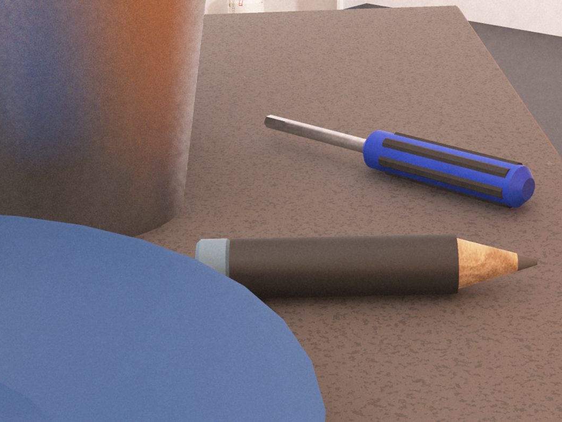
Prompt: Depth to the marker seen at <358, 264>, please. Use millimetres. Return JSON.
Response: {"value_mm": 325}

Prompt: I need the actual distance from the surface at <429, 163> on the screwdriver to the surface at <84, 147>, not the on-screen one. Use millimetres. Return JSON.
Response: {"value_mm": 110}

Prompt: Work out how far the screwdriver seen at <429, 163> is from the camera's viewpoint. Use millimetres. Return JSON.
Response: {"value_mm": 401}

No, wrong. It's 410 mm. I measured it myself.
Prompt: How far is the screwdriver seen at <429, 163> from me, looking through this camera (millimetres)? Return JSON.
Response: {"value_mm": 410}

